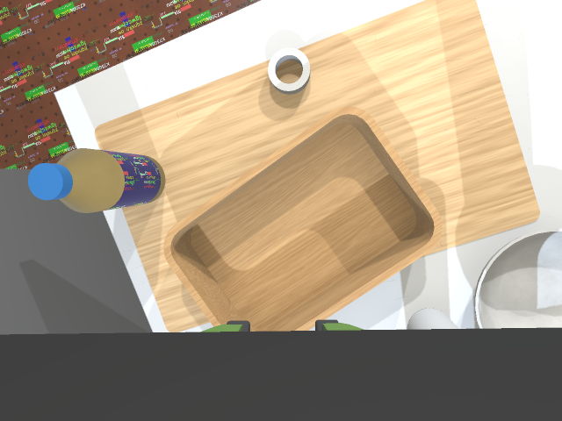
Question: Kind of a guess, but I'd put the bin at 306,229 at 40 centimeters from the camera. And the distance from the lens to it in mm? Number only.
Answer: 474

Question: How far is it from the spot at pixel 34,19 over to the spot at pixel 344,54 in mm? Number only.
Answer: 1249

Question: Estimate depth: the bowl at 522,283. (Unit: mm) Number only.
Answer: 458

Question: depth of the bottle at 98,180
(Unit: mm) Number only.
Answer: 350

